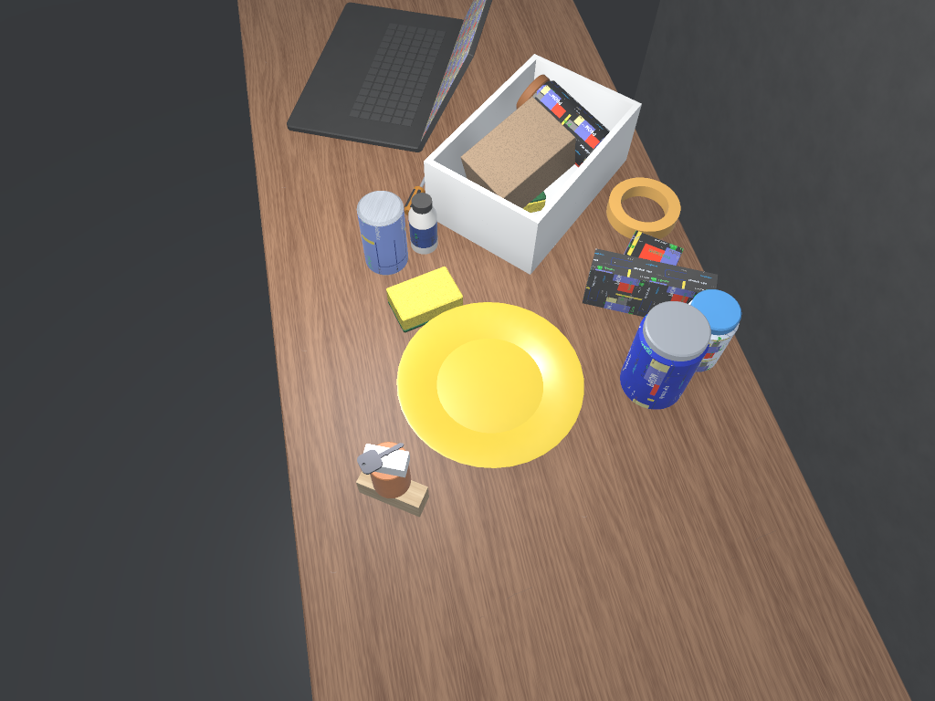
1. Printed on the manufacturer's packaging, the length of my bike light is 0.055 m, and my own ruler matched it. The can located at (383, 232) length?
About 0.128 m
